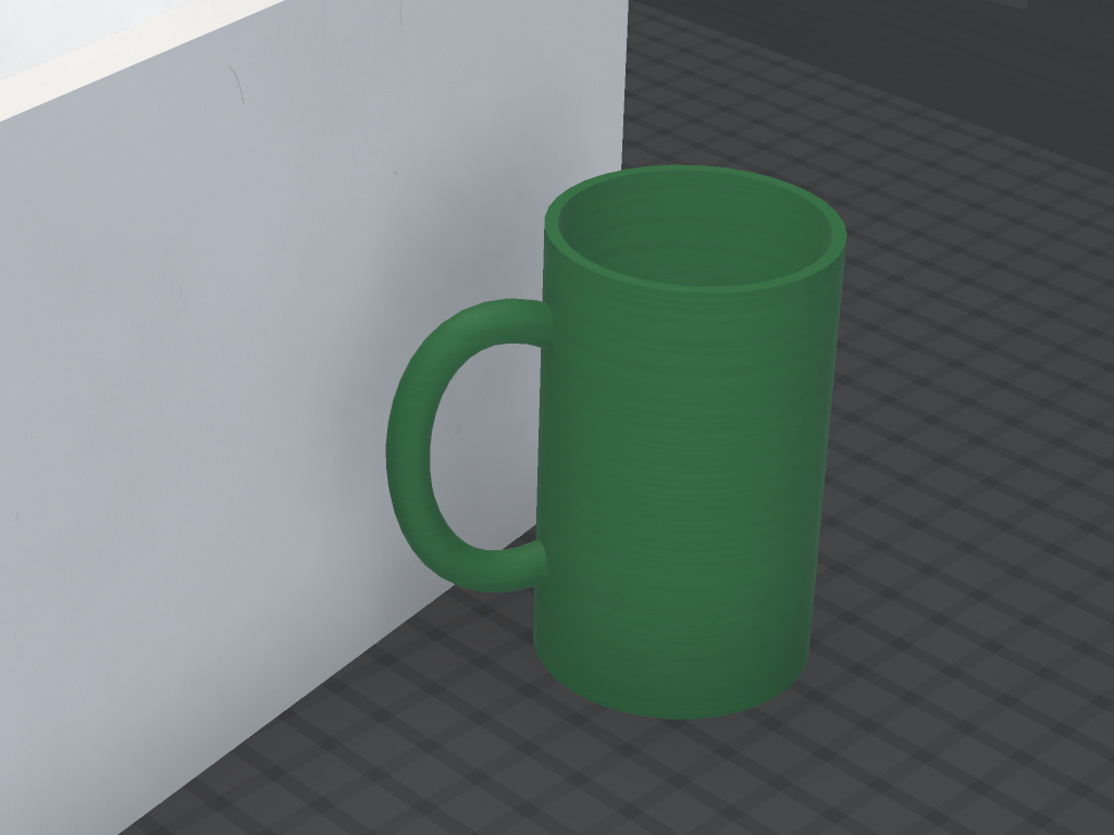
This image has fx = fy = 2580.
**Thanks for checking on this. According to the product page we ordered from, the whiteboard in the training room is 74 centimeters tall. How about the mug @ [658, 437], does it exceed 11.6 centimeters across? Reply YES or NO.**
NO

